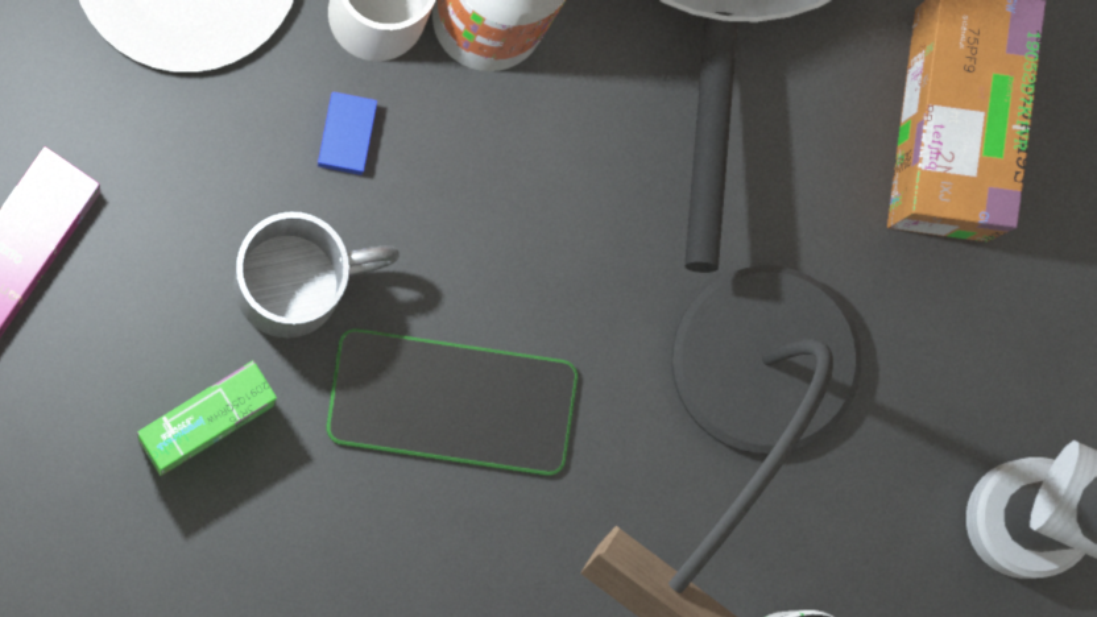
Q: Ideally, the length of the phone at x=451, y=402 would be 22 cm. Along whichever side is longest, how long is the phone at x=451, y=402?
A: Probably 16 cm.
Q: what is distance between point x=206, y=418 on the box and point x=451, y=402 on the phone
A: approx 18 cm
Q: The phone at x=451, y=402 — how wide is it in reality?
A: Something like 8 cm.
